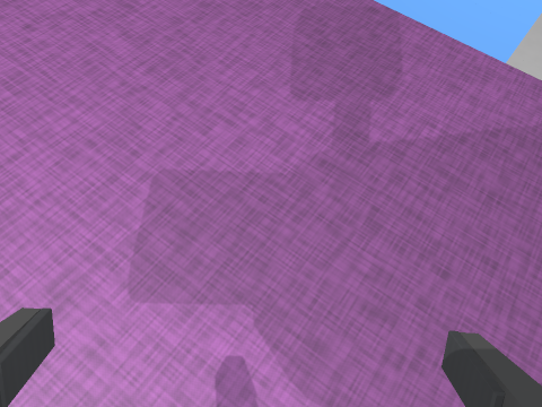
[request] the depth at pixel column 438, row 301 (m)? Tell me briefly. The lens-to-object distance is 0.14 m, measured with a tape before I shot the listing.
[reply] 0.14 m from the camera.
